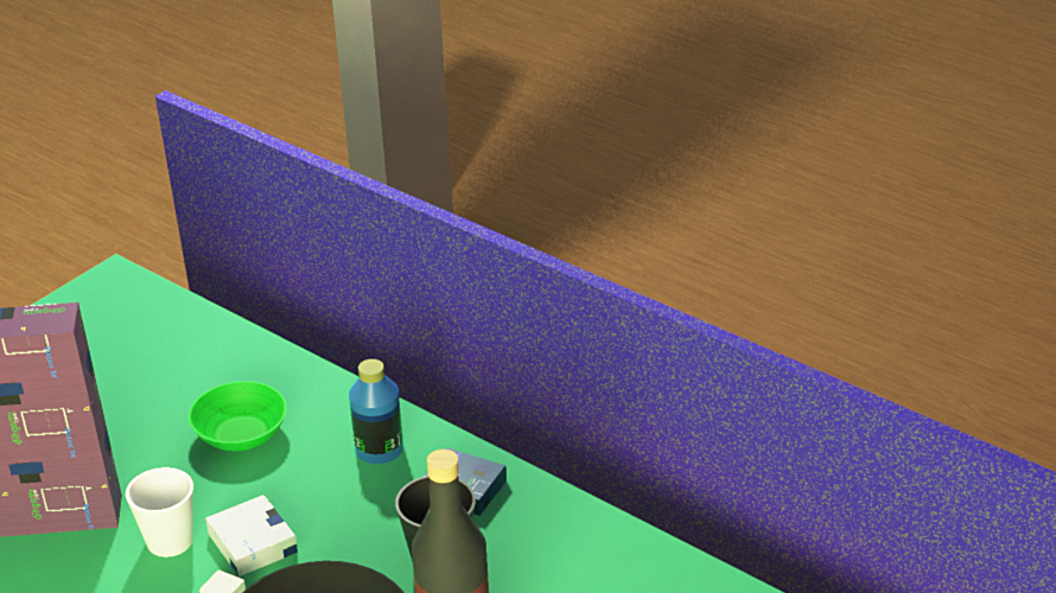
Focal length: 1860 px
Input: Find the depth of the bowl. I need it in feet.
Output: 7.7 ft
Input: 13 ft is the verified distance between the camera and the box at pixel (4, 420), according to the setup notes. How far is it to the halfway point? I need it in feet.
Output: 6.5 ft
